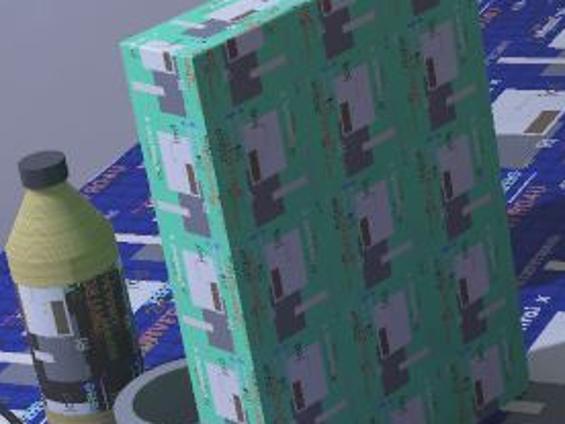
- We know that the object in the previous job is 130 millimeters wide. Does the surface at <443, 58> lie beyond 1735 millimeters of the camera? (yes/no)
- No.
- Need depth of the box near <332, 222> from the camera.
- 1181 millimeters.
